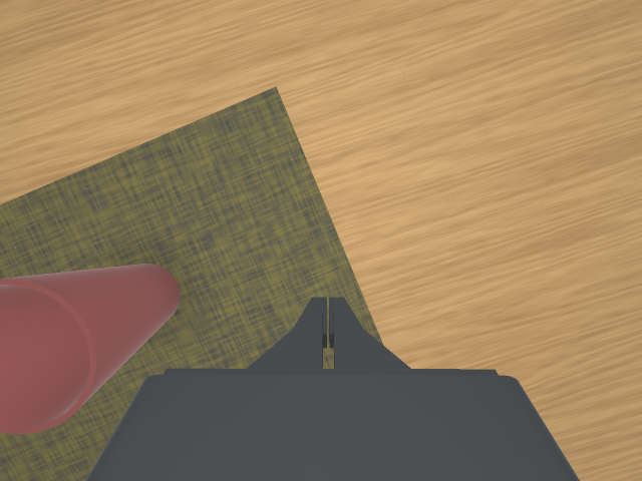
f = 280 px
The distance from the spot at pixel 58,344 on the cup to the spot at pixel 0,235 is 13.3cm.
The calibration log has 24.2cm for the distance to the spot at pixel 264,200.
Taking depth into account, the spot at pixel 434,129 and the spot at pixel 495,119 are 5.2cm apart.
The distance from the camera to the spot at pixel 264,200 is 24.2cm.
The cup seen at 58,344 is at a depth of 18.8cm.
